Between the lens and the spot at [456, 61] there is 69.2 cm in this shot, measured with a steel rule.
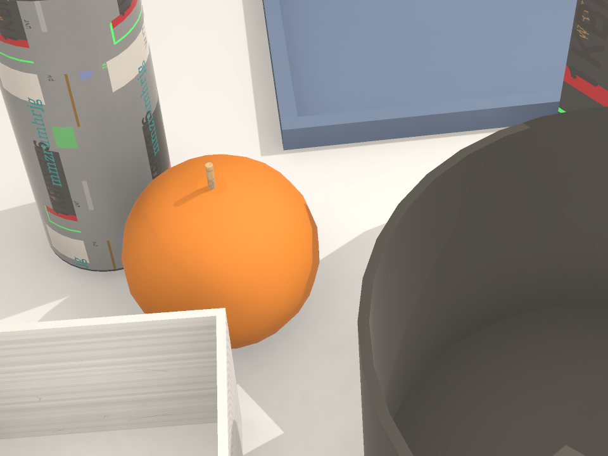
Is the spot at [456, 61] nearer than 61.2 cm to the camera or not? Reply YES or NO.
NO.
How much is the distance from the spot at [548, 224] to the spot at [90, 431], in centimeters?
I get 23.5 cm.
